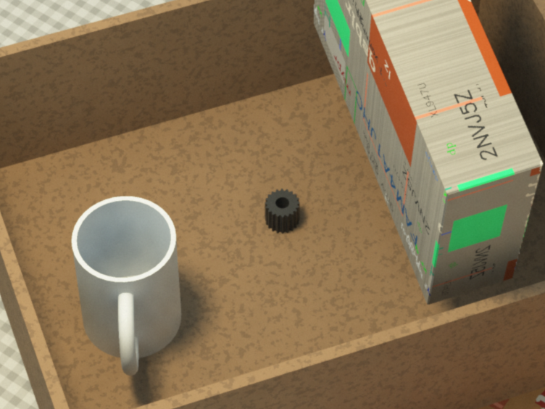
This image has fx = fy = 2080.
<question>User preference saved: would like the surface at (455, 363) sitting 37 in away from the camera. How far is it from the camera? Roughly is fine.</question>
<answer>Approx. 51 in.</answer>
